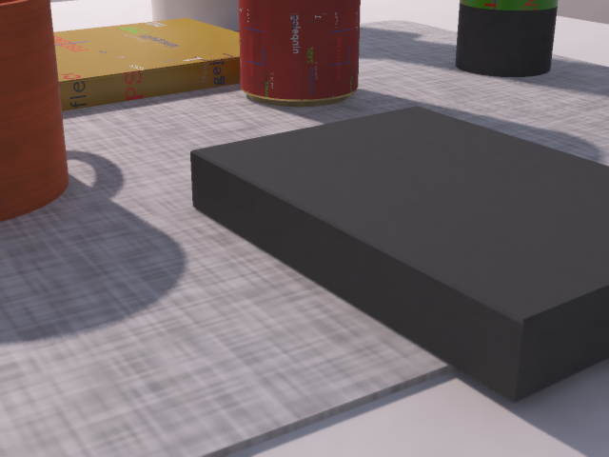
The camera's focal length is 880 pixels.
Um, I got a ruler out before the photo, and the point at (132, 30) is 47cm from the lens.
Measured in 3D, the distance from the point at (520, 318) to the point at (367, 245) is 4.4cm.
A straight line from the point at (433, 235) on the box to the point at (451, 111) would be 17.8cm long.
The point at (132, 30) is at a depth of 47cm.
